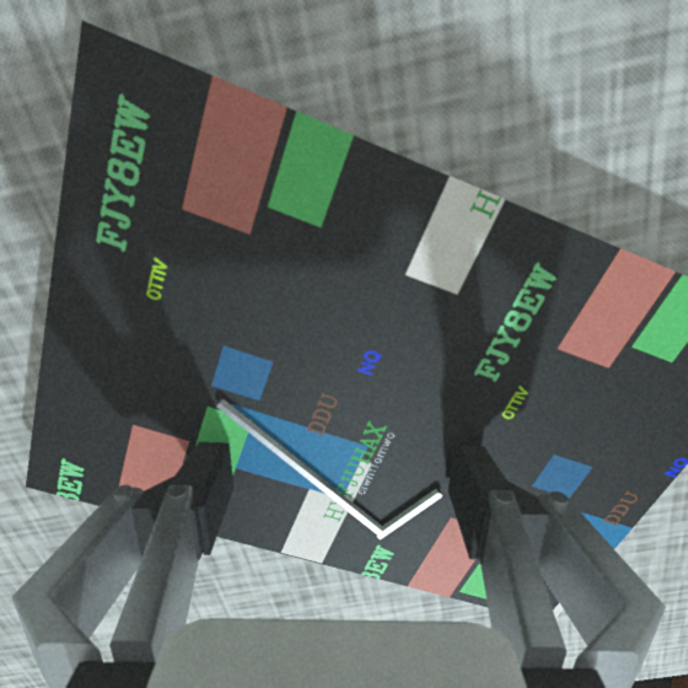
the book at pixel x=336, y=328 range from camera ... 13.3 cm
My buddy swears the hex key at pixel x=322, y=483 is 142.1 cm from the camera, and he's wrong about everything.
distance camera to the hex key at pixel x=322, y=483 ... 15.4 cm
